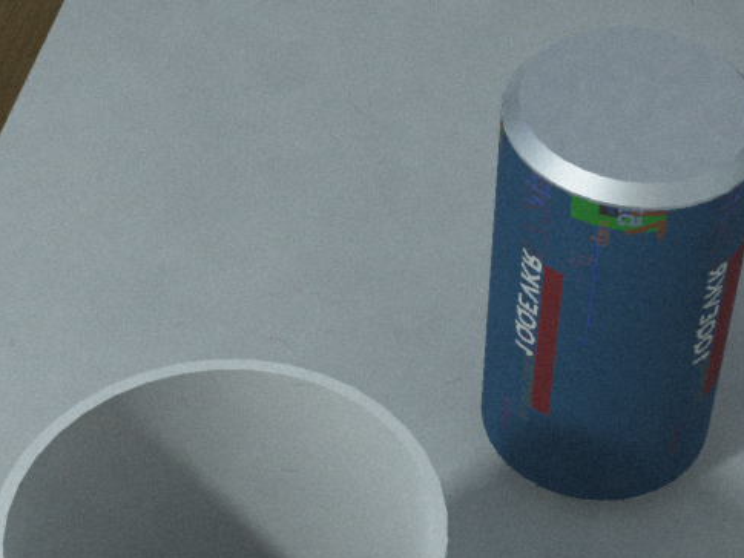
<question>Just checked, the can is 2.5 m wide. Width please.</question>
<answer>Roughly 2.5 inches. The 2.5 m figure must have the wrong number or unit.</answer>
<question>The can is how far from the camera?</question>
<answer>Approx. 18.2 inches</answer>
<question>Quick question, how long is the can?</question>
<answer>Approx. 5.2 inches</answer>
